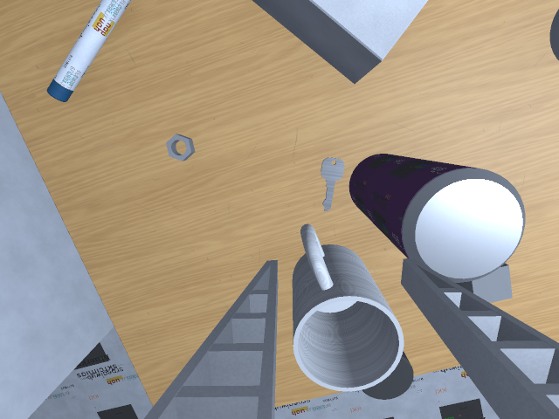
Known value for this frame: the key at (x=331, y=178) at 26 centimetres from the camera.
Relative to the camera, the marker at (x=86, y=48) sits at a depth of 23.3 centimetres.
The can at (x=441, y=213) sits 13 centimetres from the camera.
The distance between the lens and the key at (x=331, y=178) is 26 centimetres.
